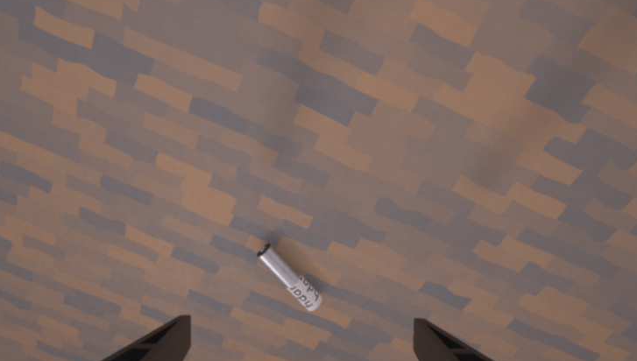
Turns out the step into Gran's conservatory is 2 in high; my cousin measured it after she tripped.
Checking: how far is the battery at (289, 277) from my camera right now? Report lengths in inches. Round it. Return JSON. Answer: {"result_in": 7}
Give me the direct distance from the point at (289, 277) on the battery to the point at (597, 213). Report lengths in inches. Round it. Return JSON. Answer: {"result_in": 6}
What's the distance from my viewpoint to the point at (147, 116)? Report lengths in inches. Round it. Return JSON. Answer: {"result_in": 6}
